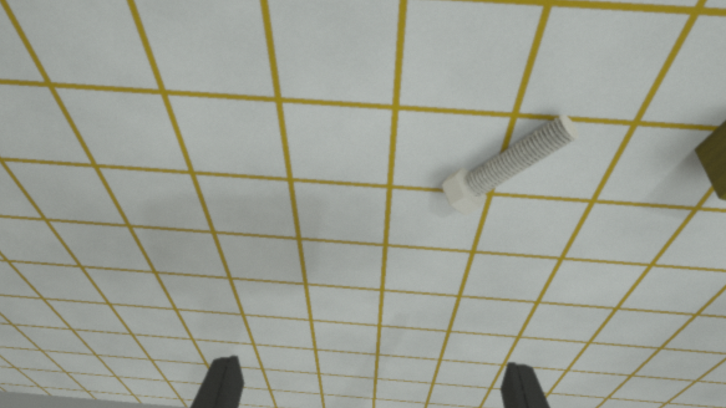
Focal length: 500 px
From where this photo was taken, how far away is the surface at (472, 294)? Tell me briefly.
Roughly 8.5 in from the viewpoint.
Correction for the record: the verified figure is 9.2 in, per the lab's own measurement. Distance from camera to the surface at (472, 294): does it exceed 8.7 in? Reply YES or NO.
YES.
